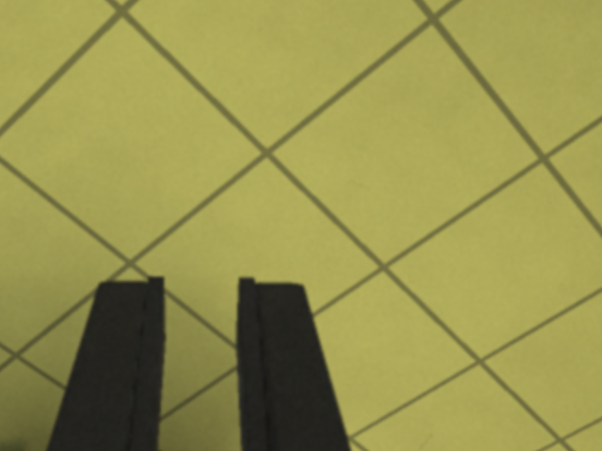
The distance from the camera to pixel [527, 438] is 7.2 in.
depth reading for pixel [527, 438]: 7.2 in
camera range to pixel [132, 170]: 5 in
